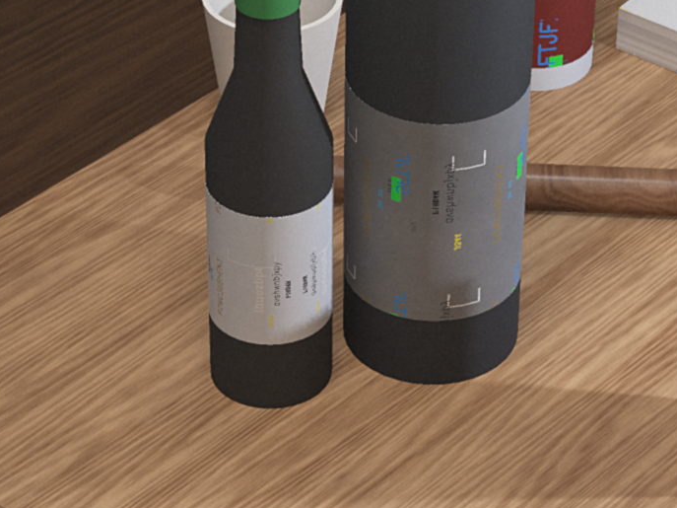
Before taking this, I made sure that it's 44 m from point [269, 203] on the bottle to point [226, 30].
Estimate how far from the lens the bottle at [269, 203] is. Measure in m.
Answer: It's 1.4 m away.
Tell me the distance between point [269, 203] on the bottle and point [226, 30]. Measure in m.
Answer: Roughly 0.22 m. The 44 m figure must have the wrong number or unit.
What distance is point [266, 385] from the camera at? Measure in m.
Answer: Approximately 1.47 m.
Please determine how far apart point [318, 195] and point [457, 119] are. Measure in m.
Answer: Around 0.07 m.
